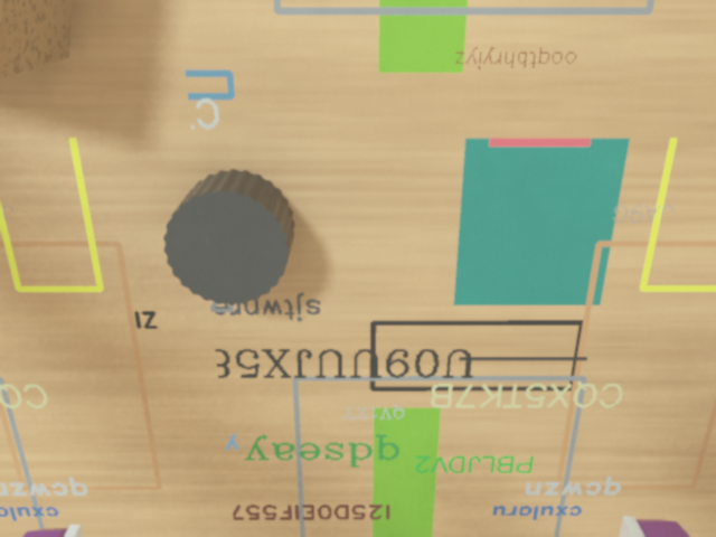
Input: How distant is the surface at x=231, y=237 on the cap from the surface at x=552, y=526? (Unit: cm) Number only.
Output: 21.4
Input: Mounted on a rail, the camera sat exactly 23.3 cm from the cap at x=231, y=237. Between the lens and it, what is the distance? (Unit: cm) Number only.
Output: 23.3
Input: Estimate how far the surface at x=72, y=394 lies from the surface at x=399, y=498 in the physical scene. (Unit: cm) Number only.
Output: 16.3
